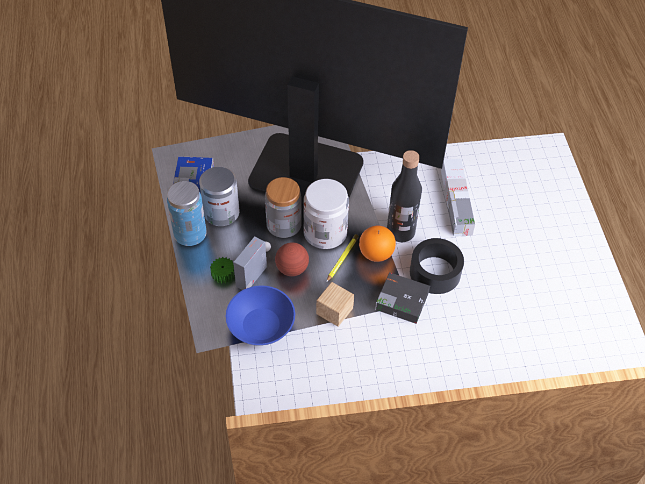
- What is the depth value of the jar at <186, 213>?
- 1.77m
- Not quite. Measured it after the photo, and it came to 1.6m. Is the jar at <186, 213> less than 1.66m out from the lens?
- yes
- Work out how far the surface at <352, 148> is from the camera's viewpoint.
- 2.89m
